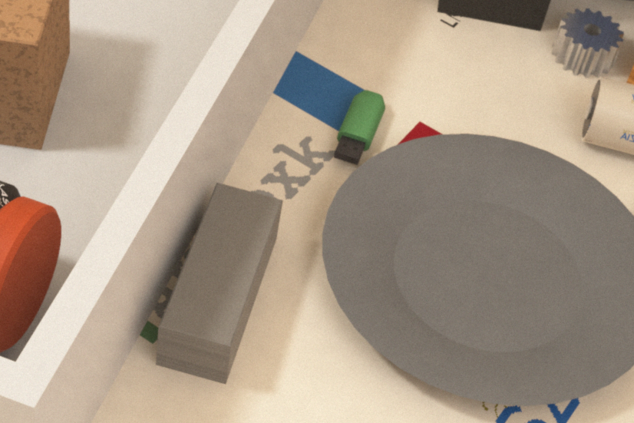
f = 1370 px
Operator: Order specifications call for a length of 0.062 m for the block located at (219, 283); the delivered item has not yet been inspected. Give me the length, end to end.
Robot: 0.085 m.
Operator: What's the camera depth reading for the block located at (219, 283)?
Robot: 0.557 m.
